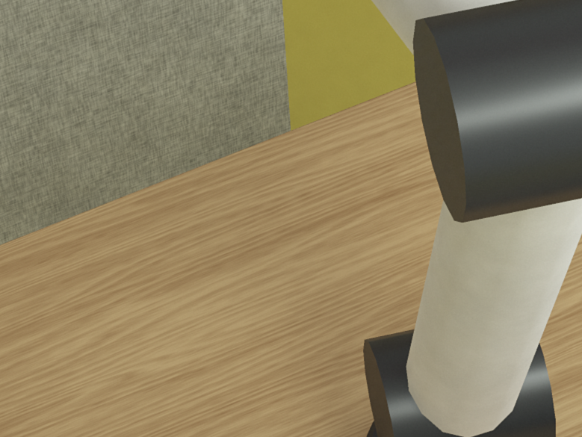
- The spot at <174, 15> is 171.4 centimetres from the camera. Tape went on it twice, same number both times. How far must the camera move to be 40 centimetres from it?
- That would be 131.4 centimetres.
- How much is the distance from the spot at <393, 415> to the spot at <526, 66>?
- Straight line: 32.5 centimetres.
